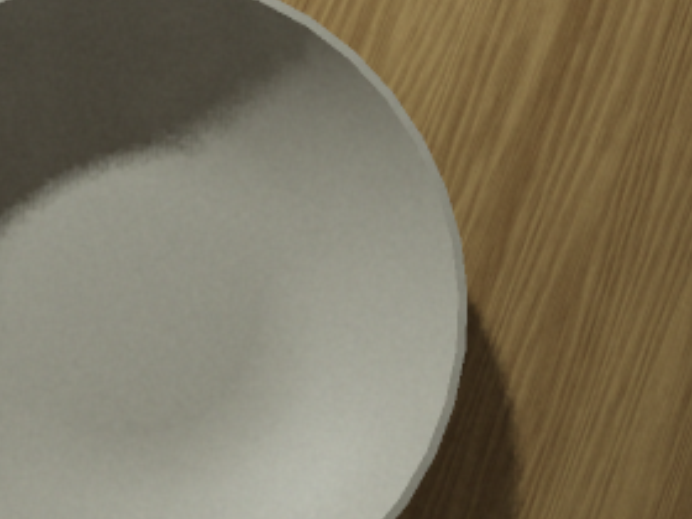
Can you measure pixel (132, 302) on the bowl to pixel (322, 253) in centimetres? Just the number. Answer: 6.2
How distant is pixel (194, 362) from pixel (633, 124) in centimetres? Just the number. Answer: 18.2
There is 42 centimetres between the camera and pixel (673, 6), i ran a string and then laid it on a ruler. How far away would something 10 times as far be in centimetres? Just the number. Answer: 420
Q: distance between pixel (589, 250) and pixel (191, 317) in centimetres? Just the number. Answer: 15.9
